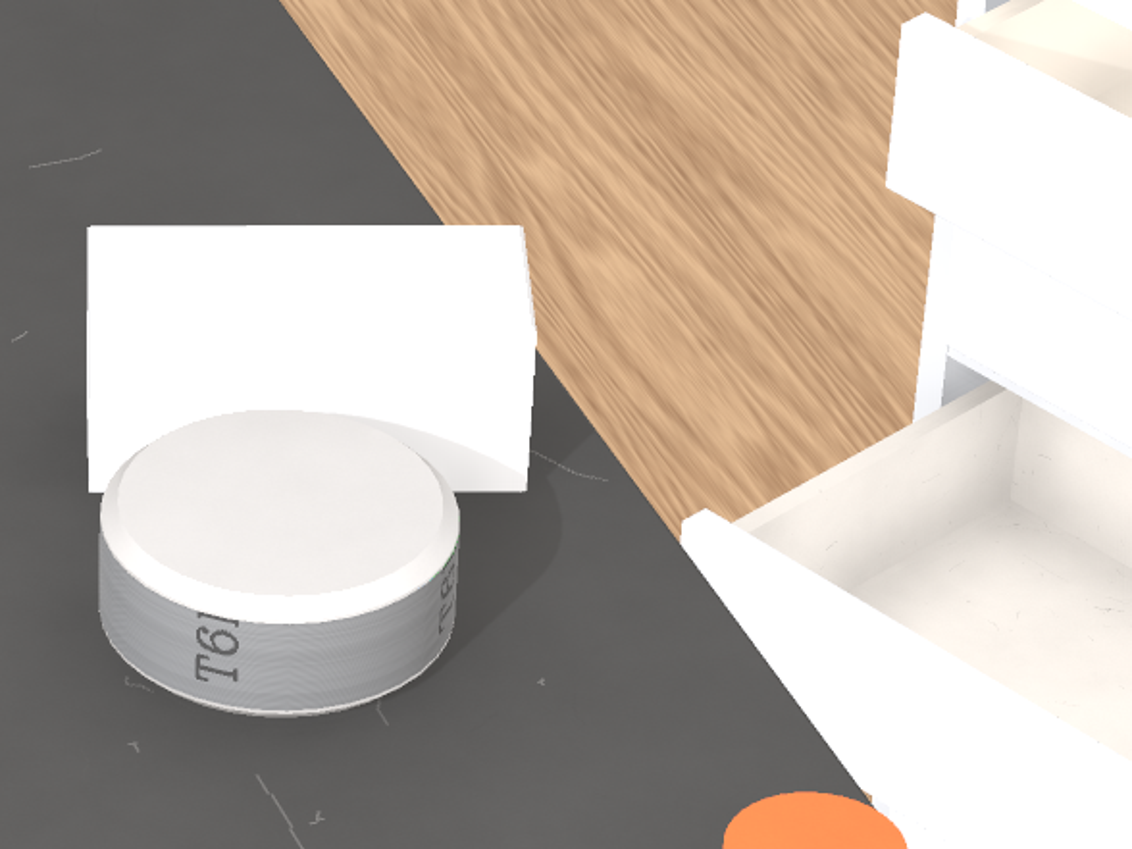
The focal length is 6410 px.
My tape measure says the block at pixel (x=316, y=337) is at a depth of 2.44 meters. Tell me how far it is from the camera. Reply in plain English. Depth: 2.44 meters.
